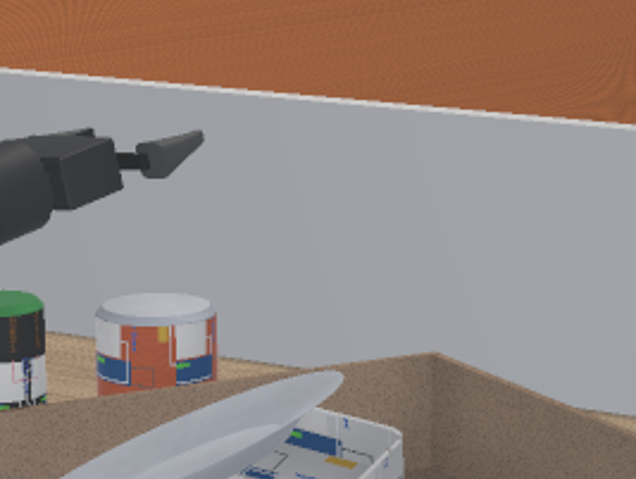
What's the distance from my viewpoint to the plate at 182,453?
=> 1.7 m
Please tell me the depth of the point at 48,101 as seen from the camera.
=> 2.35 m
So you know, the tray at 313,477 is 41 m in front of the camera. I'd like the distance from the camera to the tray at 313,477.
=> 41 m can't be right. It looks like about 1.74 m.
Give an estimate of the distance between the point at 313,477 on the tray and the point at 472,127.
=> 0.49 m
